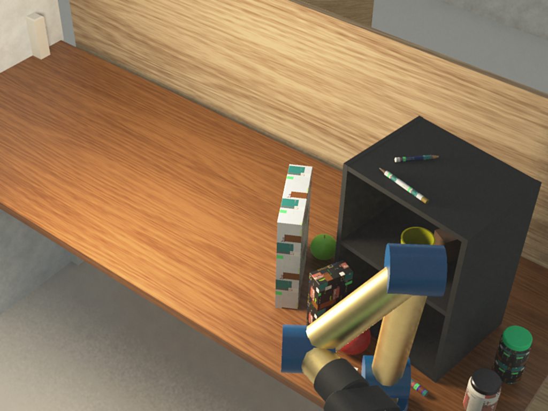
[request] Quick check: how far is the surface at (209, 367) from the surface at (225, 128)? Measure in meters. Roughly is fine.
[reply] 1 meter
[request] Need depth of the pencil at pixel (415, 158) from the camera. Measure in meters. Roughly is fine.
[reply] 1.8 meters
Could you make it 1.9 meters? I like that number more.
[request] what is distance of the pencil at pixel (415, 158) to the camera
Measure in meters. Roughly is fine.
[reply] 1.8 meters
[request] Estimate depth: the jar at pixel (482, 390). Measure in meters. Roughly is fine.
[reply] 1.8 meters
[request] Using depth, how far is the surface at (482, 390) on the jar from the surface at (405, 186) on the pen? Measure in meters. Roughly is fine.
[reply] 0.4 meters
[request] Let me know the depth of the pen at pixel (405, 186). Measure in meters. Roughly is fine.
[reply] 1.7 meters
